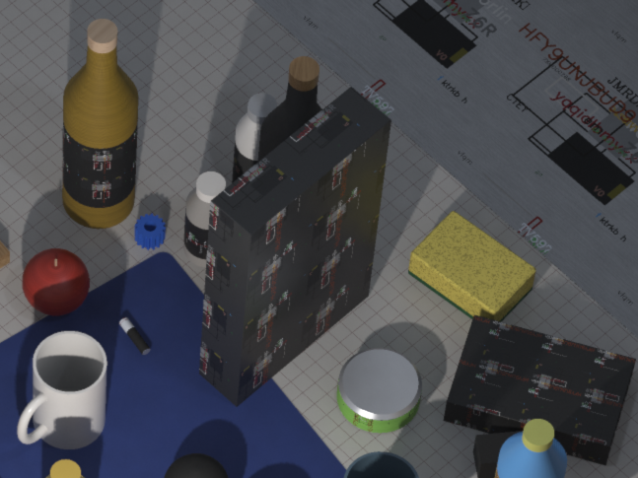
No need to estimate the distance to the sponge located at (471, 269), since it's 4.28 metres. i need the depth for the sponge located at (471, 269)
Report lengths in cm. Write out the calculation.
Depth ≈ 428.0 cm (given)
Answer: 428.0 cm
